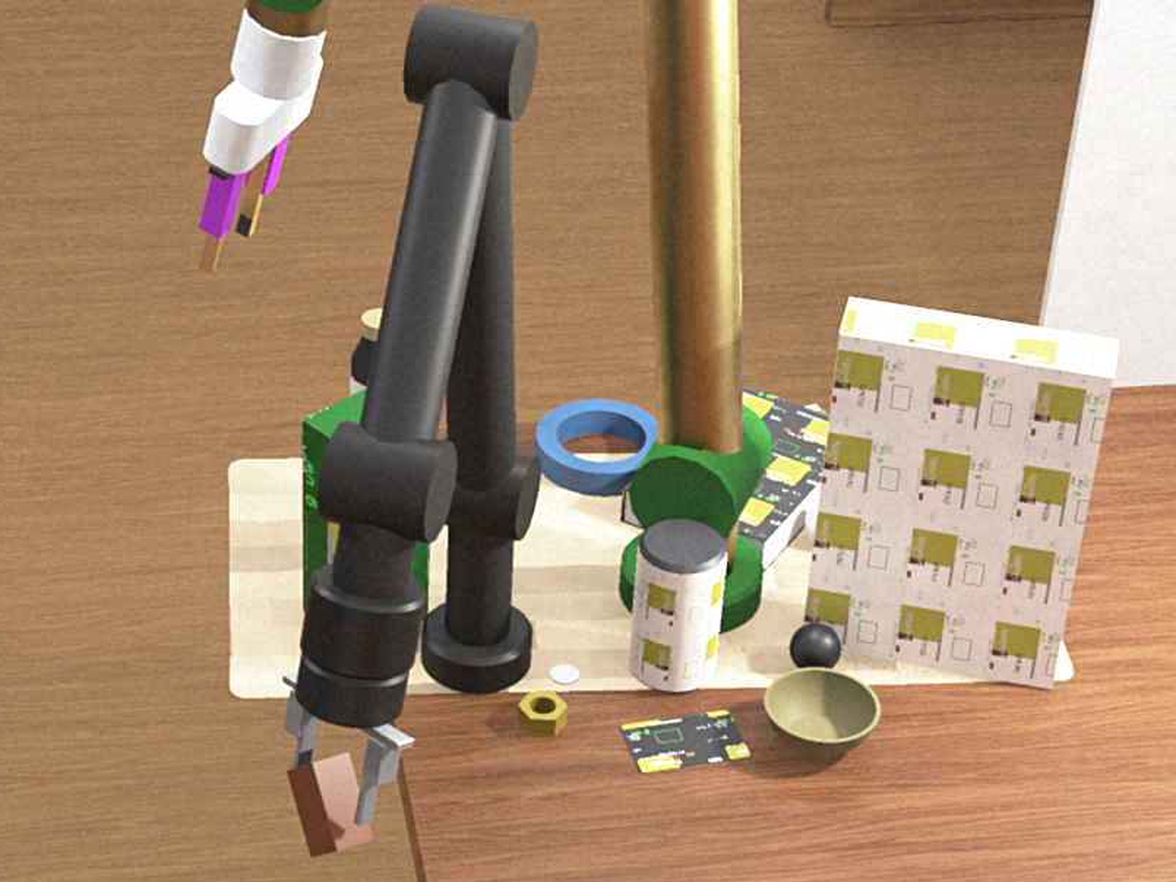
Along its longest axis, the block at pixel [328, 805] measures 6 centimetres.
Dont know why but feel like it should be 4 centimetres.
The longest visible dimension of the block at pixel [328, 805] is 6 centimetres.
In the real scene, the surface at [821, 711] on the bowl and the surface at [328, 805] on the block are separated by 47 centimetres, point to point.
